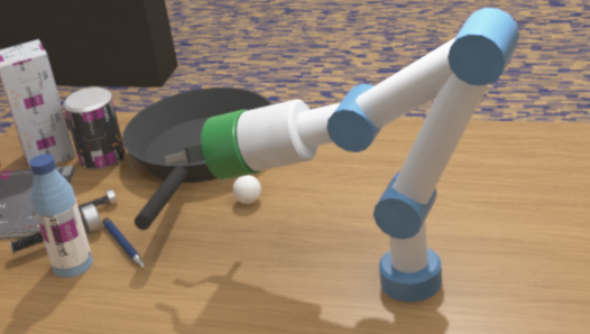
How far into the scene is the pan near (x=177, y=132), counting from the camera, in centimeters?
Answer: 154.3 cm
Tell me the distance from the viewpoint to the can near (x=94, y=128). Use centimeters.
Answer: 143.9 cm
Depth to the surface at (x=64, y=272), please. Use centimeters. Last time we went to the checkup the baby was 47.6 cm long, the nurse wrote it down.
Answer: 125.4 cm
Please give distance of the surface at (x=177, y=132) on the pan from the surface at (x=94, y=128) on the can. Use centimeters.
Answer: 15.3 cm
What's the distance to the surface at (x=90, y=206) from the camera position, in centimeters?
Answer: 132.5 cm
